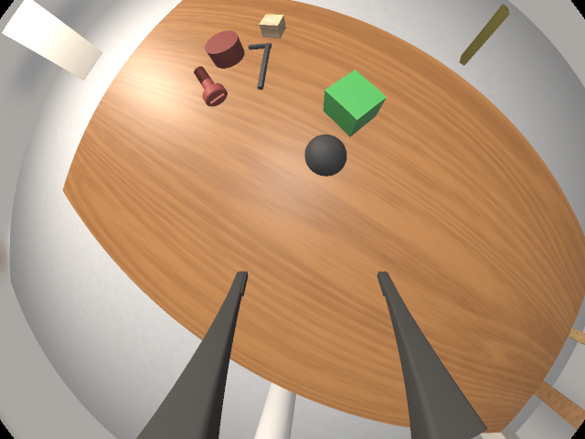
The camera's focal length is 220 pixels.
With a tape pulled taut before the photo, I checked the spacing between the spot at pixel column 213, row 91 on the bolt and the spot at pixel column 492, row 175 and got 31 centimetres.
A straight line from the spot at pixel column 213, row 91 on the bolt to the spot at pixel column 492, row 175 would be 31 centimetres long.
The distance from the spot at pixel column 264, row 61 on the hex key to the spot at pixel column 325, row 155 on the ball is 13.7 centimetres.
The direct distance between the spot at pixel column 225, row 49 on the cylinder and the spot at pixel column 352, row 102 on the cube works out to 14.6 centimetres.
